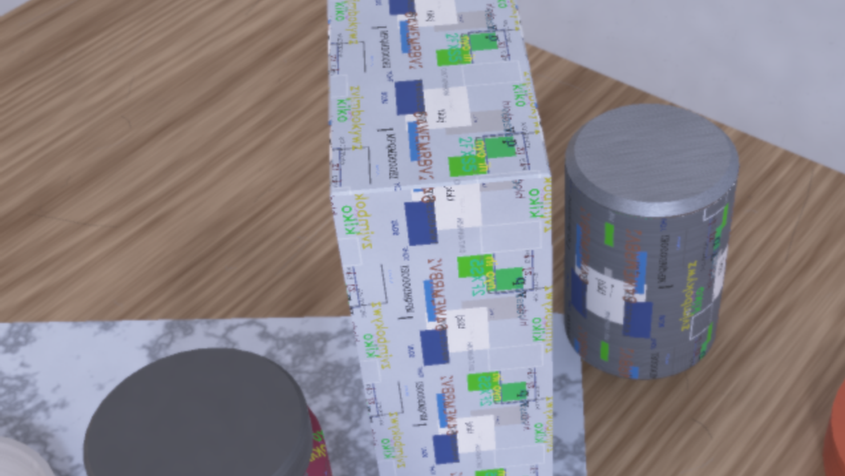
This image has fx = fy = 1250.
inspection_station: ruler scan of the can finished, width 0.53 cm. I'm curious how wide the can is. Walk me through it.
0.53 cm can't be right, so I'll go by the picture.
Distance ≈ 54.2 cm
Edge pixels: (565, 241), (728, 241)
Span in pixels = 728 - 565 = 163 px
Physical span = distance · span in pixels / focal length = 54.2 · 163 / 1250 = 7.1 cm
